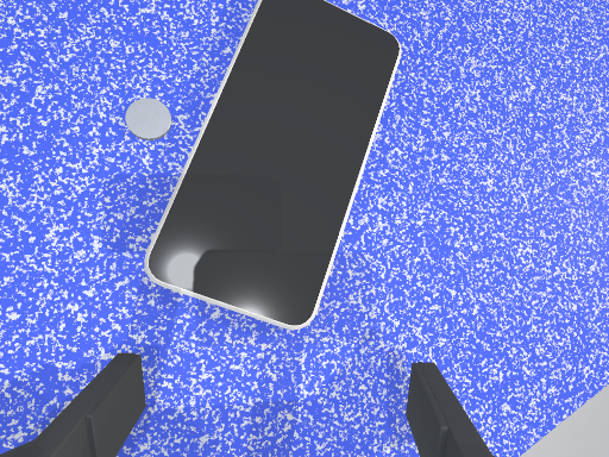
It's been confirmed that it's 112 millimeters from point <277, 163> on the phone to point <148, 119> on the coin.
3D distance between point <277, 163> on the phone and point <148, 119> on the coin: 112 millimeters
